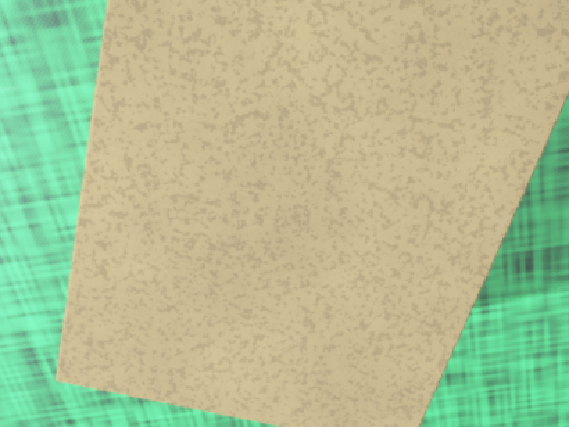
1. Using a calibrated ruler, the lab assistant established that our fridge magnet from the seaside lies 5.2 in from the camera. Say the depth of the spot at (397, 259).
approximately 8.8 in
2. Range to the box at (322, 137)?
approximately 8.1 in
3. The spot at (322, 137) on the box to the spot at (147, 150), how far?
approximately 2 in
